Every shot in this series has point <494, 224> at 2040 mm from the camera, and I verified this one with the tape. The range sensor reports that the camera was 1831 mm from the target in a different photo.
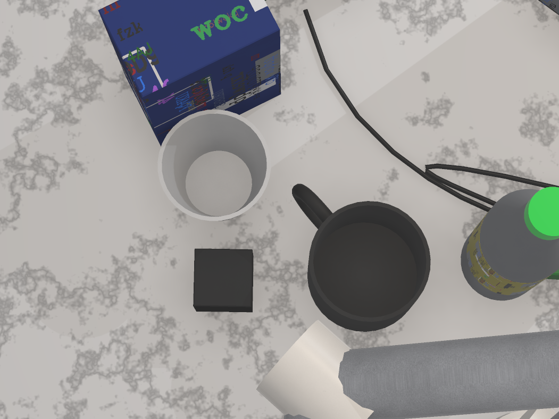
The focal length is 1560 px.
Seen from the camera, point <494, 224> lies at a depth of 2040 mm.
